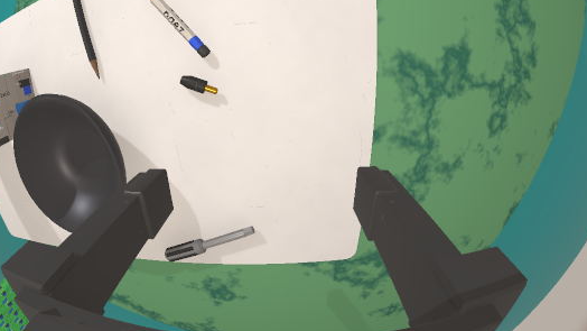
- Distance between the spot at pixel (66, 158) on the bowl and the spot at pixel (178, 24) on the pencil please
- 20 cm
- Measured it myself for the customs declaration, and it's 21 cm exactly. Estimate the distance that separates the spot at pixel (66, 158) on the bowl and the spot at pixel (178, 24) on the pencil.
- 21 cm
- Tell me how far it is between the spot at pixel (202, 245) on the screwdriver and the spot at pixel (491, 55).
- 40 cm
